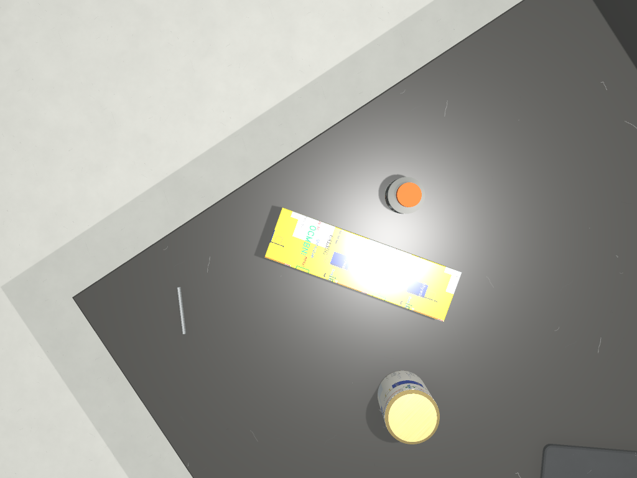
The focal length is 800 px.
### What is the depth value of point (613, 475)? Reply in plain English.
Maybe 106.4 centimeters.

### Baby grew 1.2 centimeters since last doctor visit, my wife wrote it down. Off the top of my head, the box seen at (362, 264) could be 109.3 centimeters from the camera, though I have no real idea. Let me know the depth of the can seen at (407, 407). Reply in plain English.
Around 95 centimeters.

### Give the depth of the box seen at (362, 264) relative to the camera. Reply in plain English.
Roughly 100 centimeters from the viewpoint.

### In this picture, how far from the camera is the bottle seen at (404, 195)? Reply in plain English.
Looks like 96.8 centimeters.

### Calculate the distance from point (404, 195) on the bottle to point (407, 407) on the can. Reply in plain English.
I get 25.4 centimeters.

